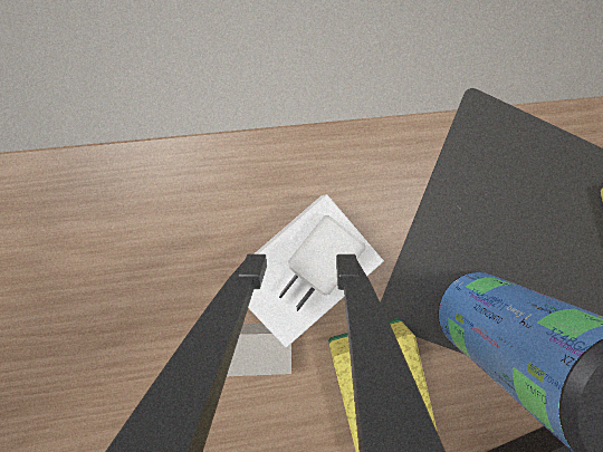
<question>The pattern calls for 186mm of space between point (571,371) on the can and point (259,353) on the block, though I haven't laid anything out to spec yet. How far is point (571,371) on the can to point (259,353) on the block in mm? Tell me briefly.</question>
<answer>Straight-line distance, point (571,371) on the can to point (259,353) on the block: 182mm.</answer>
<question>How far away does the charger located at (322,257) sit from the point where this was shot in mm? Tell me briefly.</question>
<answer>In camera coordinates, the charger located at (322,257) has a depth of 169mm.</answer>
